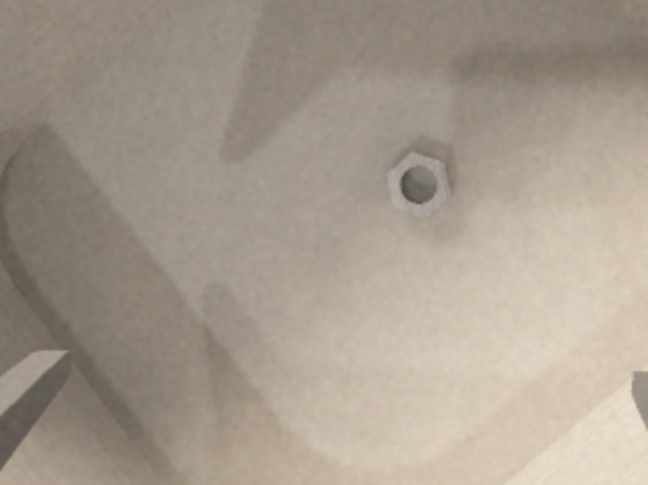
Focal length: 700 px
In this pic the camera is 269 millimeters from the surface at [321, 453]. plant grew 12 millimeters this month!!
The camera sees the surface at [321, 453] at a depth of 269 millimeters.
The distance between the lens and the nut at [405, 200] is 244 millimeters.
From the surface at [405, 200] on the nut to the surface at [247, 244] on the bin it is 63 millimeters.
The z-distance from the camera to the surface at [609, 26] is 236 millimeters.
